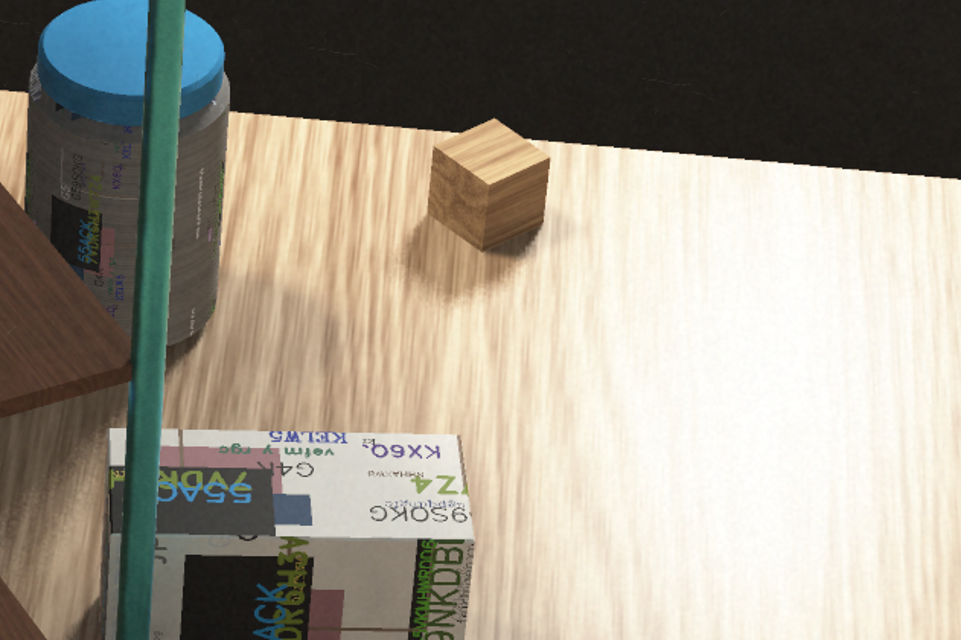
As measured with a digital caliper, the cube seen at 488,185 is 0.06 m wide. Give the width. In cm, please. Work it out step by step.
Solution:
True span ≈ 6.0 cm (your figure)
Answer: 6.0 cm
